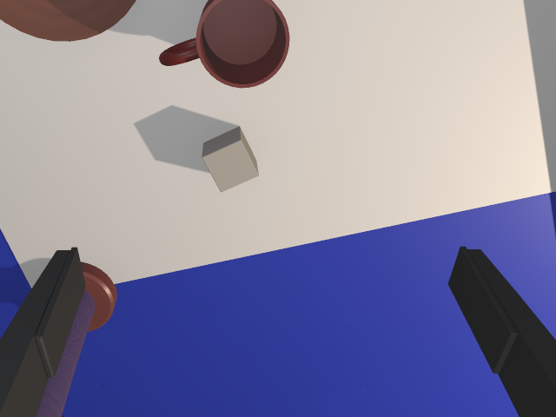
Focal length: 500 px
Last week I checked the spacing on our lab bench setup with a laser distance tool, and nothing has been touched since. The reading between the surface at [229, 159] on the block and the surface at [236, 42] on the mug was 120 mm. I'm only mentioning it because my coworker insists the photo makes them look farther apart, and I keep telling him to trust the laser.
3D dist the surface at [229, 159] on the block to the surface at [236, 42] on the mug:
120 mm
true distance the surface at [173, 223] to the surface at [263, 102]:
185 mm
